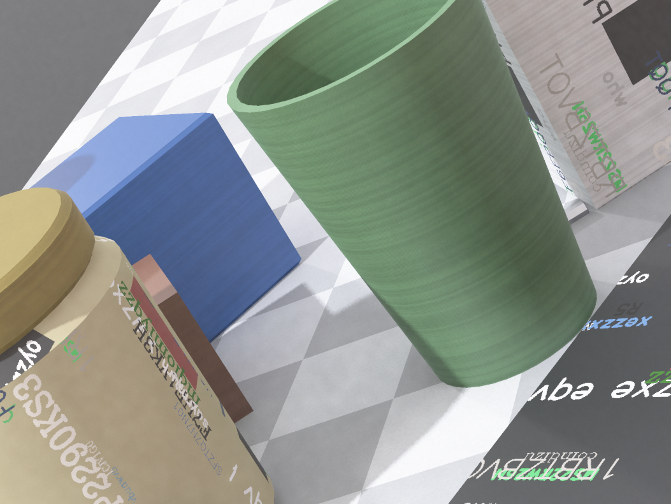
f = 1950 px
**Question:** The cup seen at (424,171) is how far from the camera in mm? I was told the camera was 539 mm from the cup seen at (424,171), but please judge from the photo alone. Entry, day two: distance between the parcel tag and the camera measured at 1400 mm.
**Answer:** 489

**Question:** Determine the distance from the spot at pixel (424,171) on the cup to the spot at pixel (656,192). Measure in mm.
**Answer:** 109

